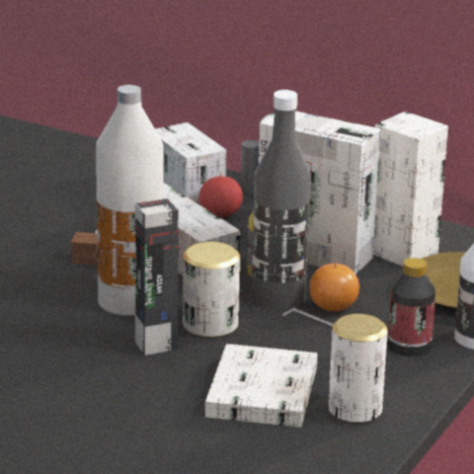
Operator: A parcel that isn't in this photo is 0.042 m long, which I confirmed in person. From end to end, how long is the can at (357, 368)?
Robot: Roughly 0.13 m at its longest.
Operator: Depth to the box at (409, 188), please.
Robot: Approximately 2.55 m.
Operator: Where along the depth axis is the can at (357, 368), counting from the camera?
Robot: Around 2.17 m.
